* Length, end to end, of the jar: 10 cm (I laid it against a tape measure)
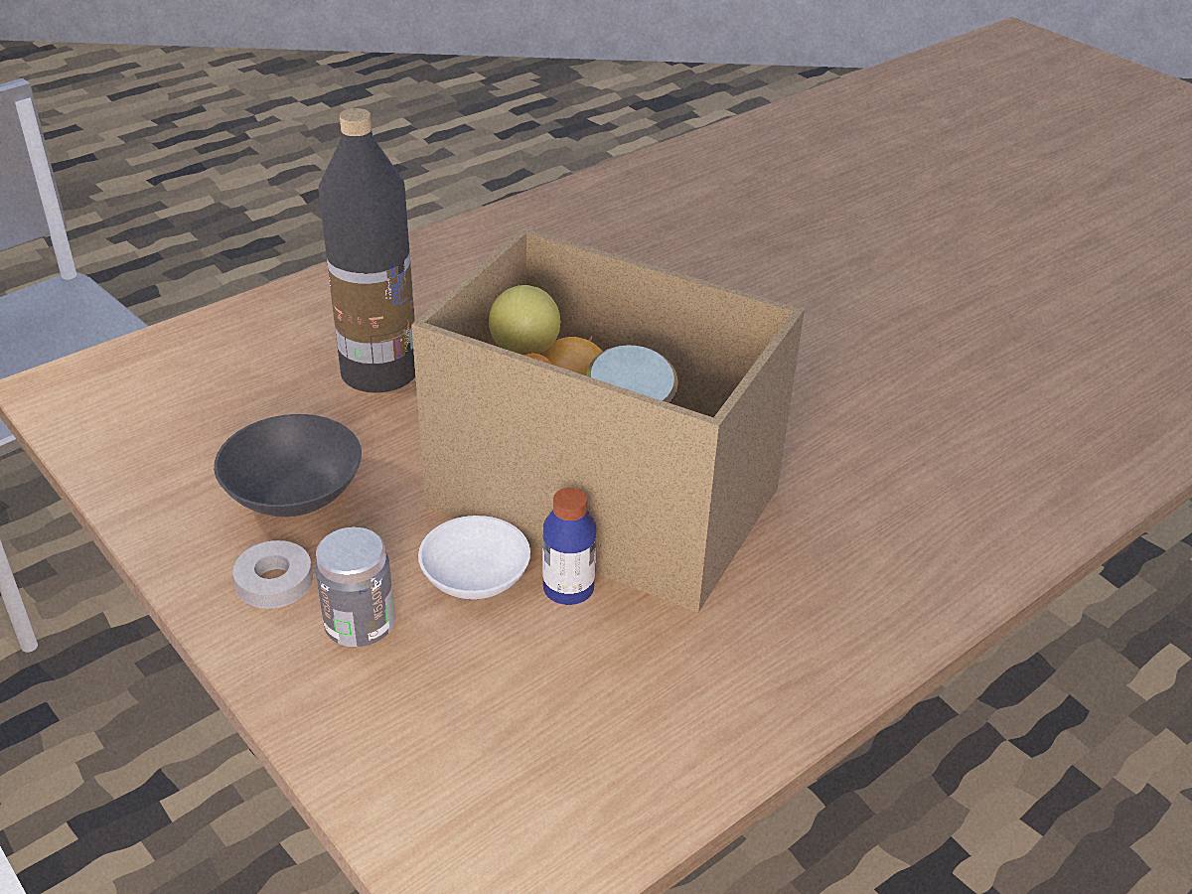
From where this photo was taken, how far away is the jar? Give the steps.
Actual span ~ 10.0 cm (from the question)
Edges: (346, 527), (363, 644)
Apparent span = sqrt((363 - 346)**2 + (644 - 527)**2) = 118 px
Focal length ~ 1310 px
Distance from the camera = focal length * actual span / apparent span = 1310 * 10.0 / 118 = 111.0 cm
